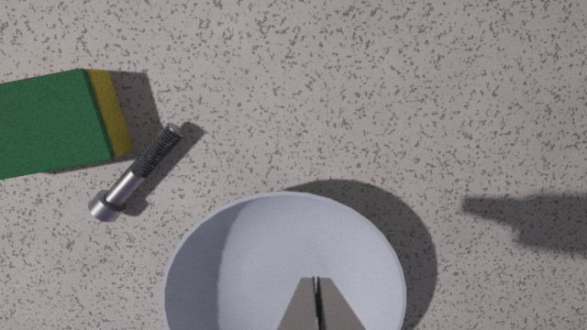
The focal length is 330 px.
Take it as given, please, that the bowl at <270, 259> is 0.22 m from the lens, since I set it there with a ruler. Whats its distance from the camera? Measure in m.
0.22 m
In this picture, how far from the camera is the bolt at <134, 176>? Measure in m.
0.19 m
